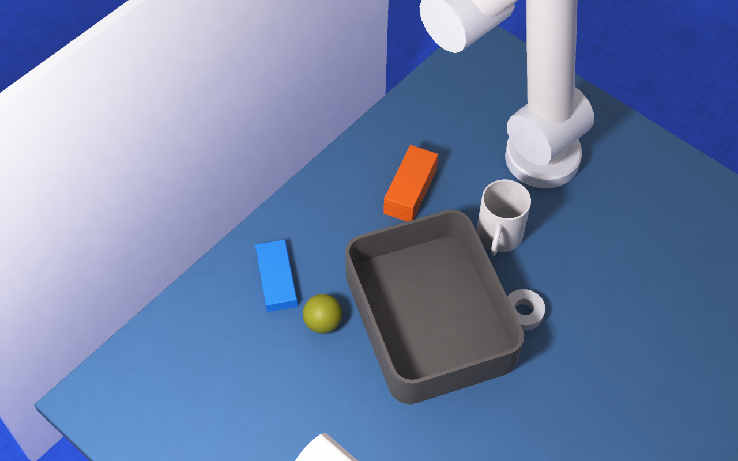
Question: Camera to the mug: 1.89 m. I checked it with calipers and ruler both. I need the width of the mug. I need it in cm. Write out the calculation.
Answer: Depth: about 189.0 cm (from the question)
Endpoints: (479, 213), (526, 222)
Span in pixels = sqrt((526 - 479)^2 + (222 - 213)^2) = 48 px
Focal length: about 1100 px
Real span = depth * span in pixels / focal length = 189.0 * 48 / 1100 = 8.2 cm
